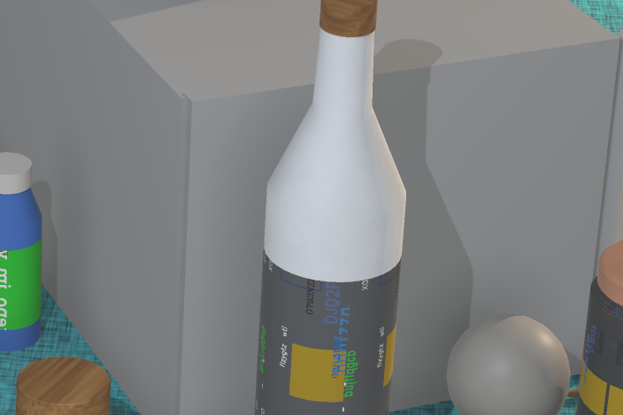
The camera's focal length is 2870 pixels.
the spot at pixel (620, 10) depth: 7.5 ft
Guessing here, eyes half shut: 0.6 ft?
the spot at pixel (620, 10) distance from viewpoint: 7.5 ft
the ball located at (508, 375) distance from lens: 5.4 ft
